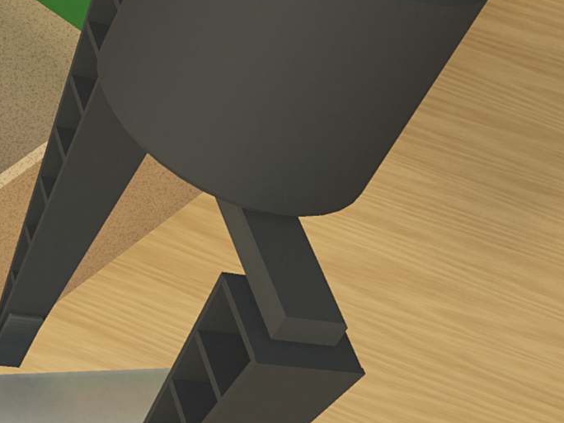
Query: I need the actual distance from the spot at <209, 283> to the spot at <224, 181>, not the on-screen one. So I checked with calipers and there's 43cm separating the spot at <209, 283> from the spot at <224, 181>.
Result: 43cm
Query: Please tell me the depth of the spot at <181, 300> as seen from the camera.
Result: 70.2cm
